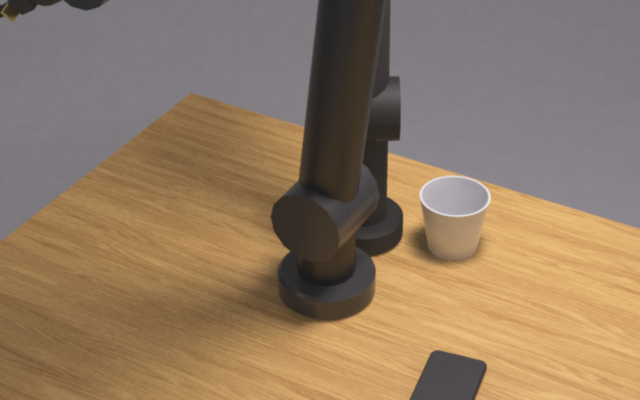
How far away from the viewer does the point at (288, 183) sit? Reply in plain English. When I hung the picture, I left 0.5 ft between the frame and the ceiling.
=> About 6.1 ft from the camera.
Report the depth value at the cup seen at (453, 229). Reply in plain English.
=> The cup seen at (453, 229) sits about 5.5 ft away.
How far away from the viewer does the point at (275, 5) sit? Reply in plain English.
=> Maybe 12.8 ft.
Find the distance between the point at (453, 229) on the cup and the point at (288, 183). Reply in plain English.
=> About 1 ft.
